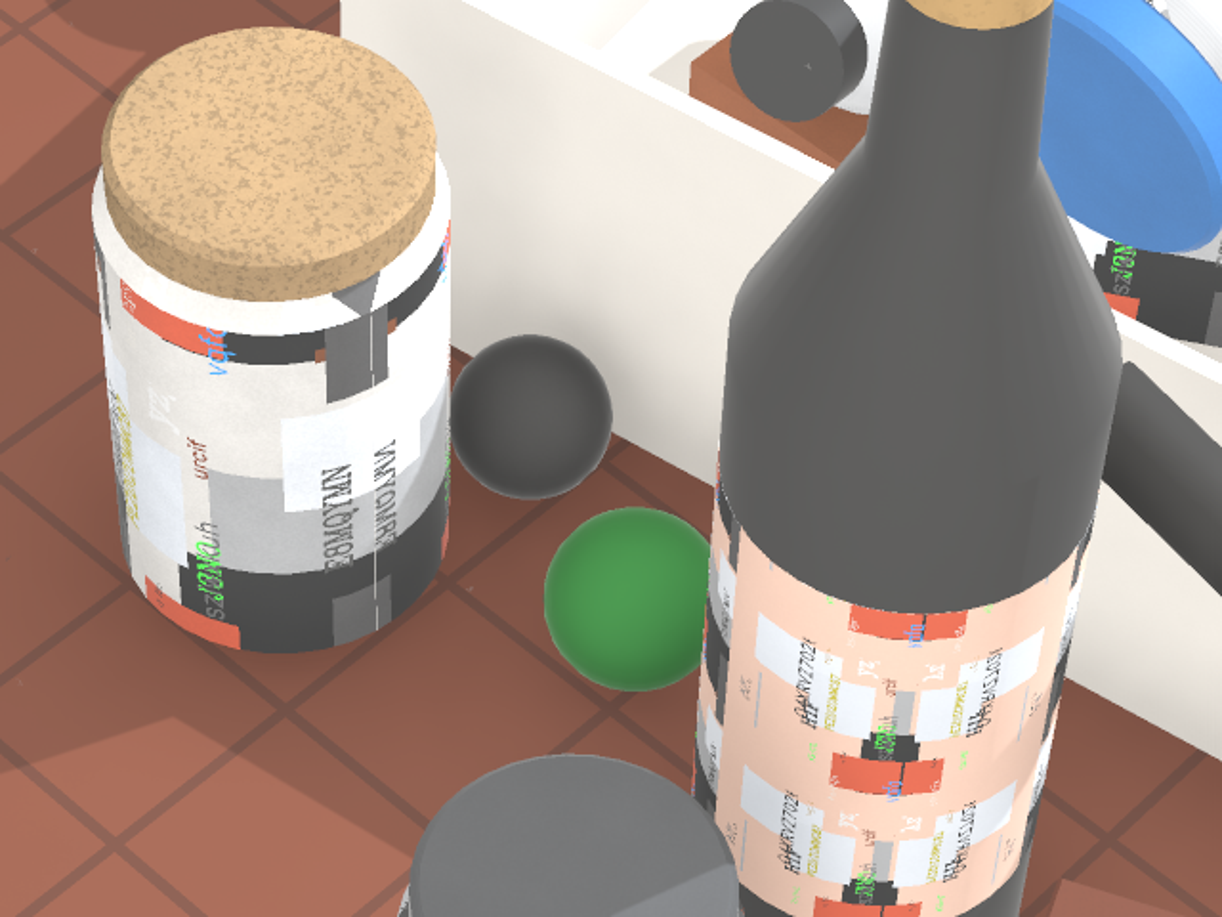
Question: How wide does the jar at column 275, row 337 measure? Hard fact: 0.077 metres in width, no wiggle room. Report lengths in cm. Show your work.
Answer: Actual size ≈ 7.7 cm, as given
No estimate is needed, so the answer is 7.7 cm.
